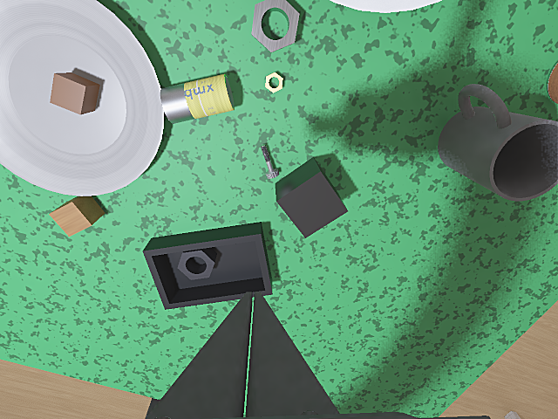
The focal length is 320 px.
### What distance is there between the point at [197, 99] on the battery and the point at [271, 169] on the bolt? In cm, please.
10.2 cm

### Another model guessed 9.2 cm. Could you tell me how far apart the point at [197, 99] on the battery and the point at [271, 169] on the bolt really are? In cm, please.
10.2 cm

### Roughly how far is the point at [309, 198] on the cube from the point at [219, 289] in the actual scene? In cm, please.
17.4 cm

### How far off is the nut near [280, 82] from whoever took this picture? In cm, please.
30.5 cm

